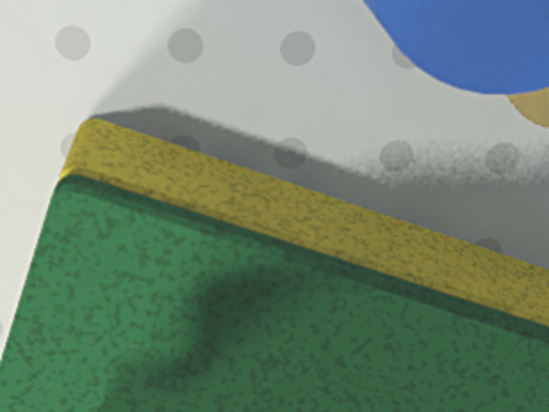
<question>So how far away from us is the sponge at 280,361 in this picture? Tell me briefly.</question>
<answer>The camera is 15.6 centimeters from the sponge at 280,361.</answer>
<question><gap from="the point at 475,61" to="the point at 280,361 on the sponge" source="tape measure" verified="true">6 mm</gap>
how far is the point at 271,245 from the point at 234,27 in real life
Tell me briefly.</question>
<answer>Straight line: 4.4 centimeters.</answer>
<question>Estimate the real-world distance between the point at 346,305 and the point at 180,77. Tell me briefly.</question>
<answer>The distance is about 5.4 centimeters.</answer>
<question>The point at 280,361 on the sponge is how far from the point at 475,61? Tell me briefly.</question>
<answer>About 6 centimeters, going by the photo. Is 6 mm a typo?</answer>
